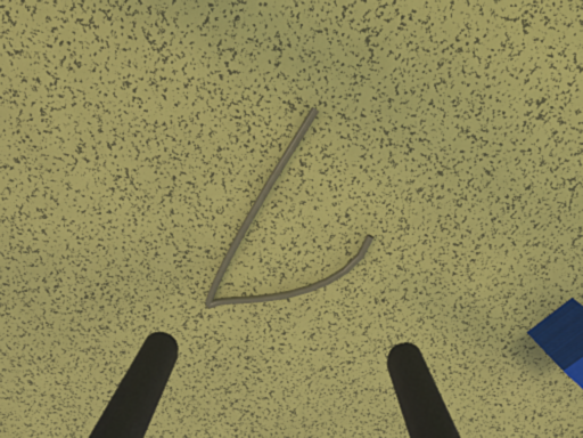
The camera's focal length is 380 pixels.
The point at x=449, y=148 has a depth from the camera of 28 cm.
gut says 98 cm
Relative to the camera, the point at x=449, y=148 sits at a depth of 28 cm.
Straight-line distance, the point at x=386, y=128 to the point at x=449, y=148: 5 cm.
